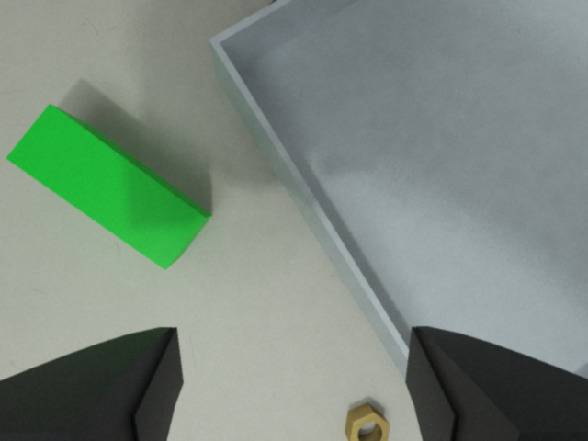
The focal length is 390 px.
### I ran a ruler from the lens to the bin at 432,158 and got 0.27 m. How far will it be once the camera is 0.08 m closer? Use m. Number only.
0.19

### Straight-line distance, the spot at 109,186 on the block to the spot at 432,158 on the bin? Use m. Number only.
0.203

